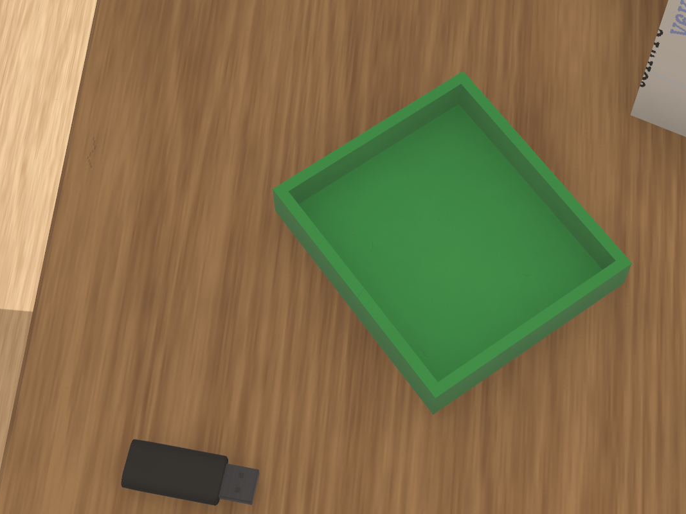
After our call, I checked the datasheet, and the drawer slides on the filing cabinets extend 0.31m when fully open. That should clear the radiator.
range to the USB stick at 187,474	0.503m
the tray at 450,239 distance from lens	0.548m
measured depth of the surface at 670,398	0.522m
